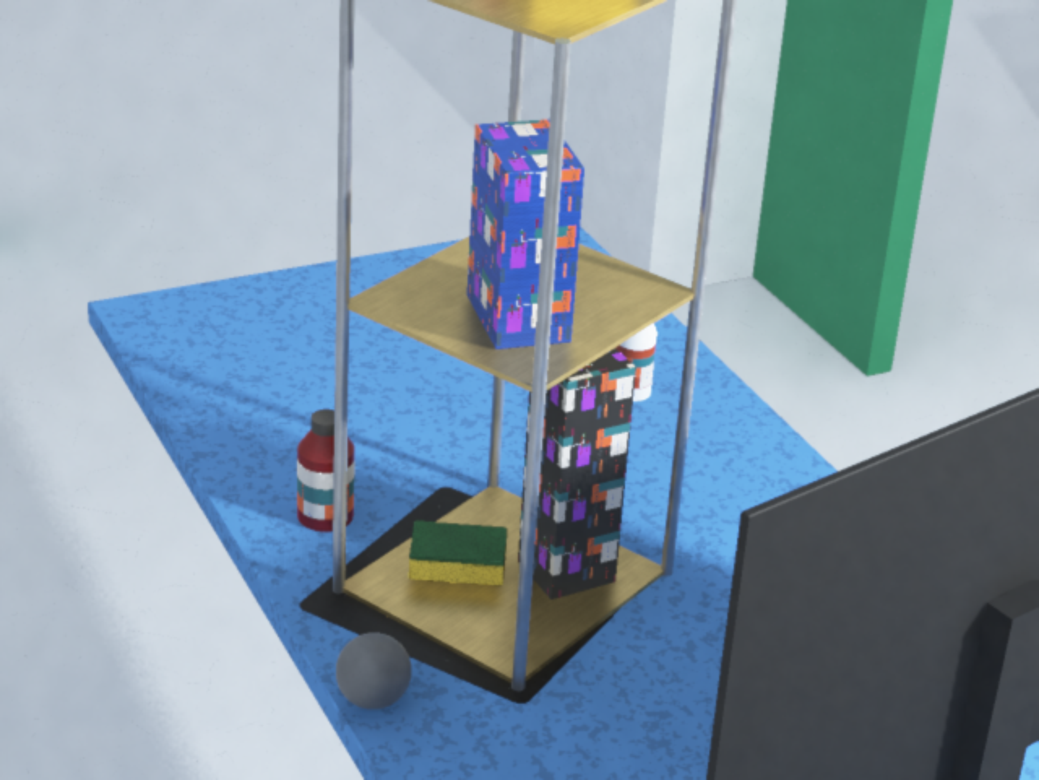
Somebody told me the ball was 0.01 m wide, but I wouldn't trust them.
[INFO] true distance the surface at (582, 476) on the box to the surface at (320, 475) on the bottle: 0.27 m.
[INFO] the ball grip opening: 0.06 m.
